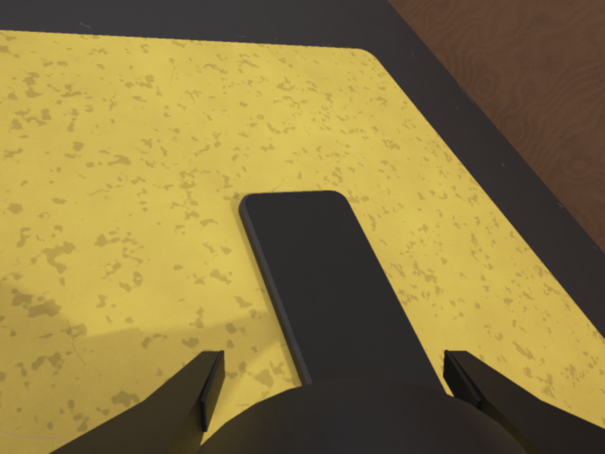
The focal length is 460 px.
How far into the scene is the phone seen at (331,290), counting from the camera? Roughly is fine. 24 centimeters
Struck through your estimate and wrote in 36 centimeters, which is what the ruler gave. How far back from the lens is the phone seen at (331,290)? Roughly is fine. 36 centimeters
